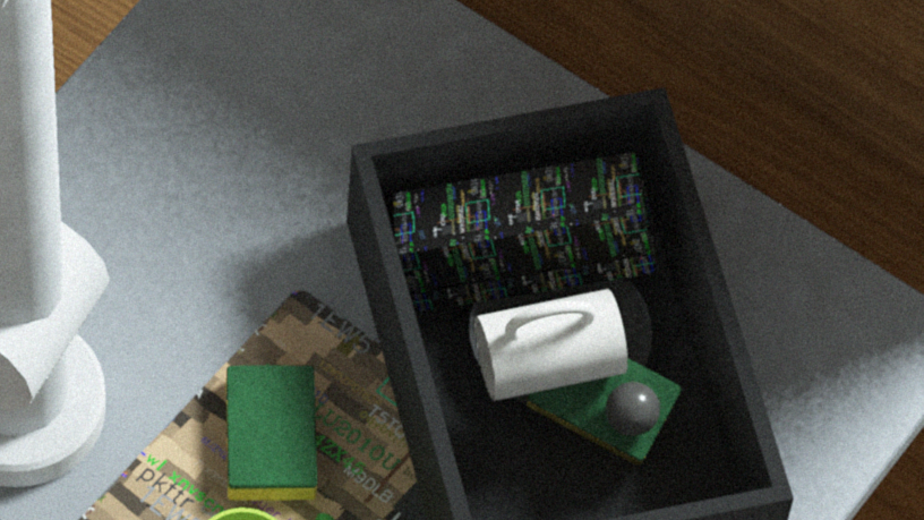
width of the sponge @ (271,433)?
0.07 meters
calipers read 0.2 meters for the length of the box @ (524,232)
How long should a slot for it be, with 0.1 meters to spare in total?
0.3 meters
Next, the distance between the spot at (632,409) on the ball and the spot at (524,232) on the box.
0.17 meters
